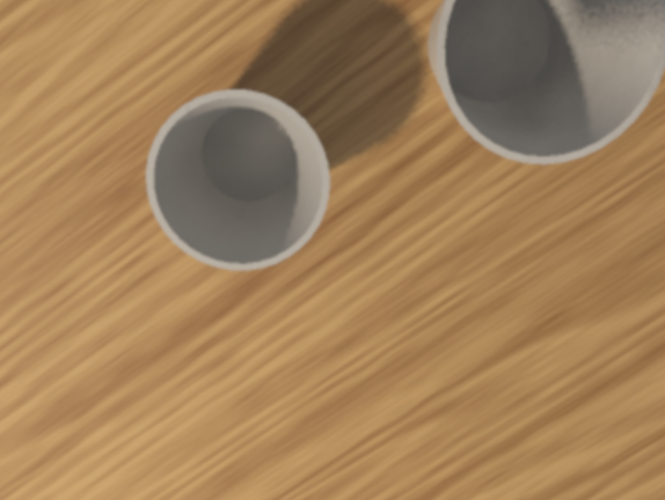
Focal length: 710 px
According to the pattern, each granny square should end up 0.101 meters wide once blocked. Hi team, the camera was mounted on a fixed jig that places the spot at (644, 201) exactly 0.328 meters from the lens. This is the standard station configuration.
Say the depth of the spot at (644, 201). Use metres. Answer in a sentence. Measured from the camera, the spot at (644, 201) is 0.328 meters away.
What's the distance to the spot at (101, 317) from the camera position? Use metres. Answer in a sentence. The camera is separated from the spot at (101, 317) by 0.329 meters.
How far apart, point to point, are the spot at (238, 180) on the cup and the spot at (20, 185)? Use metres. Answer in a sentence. Measured in 3D, the distance from the spot at (238, 180) on the cup to the spot at (20, 185) is 0.094 meters.
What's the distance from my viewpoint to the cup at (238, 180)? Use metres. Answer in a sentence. The z-distance from the camera to the cup at (238, 180) is 0.311 meters.
